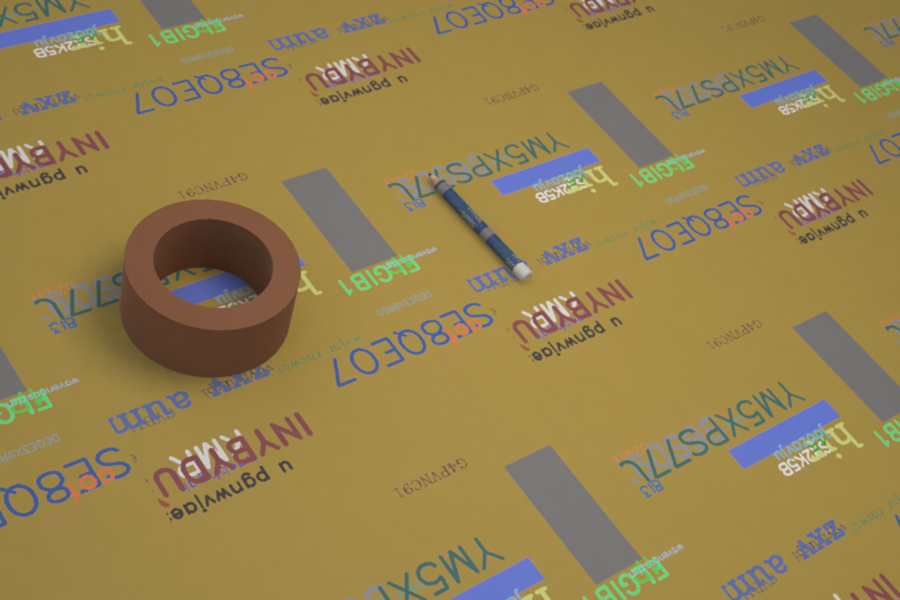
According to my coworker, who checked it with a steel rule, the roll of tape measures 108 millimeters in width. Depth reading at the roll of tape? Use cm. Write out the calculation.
Actual size ≈ 10.8 cm (given)
Opposite edges: (121, 280), (295, 296)
Apparent size = √((295 - 121)² + (296 - 280)²) = 175 px
Focal length ≈ 1410 px
Depth = focal length · actual size / apparent size = 1410 · 10.8 / 175 = 87.0 cm
